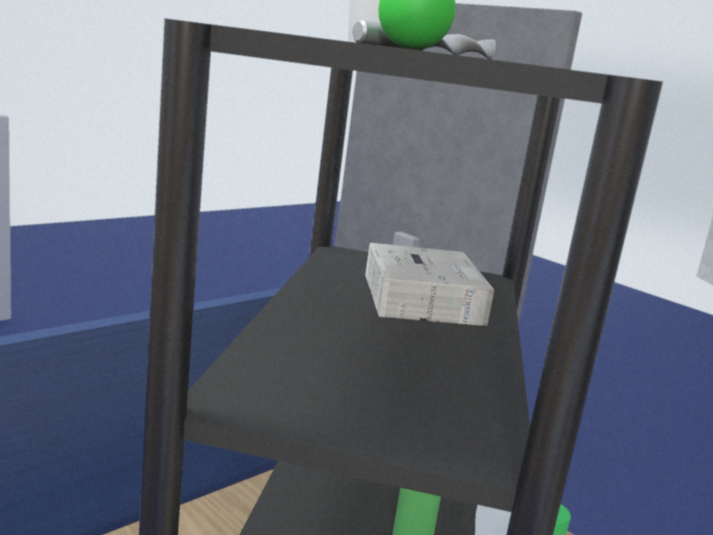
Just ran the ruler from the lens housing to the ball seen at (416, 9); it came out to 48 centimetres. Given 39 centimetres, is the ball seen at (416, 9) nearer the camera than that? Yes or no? no
